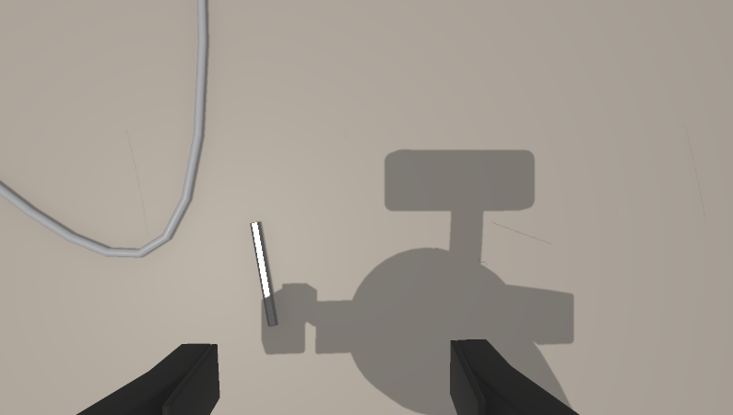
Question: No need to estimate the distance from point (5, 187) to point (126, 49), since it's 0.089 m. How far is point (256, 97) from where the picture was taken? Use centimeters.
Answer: That's 25.9cm.

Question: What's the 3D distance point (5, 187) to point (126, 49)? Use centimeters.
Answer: Straight line: 8.9cm.

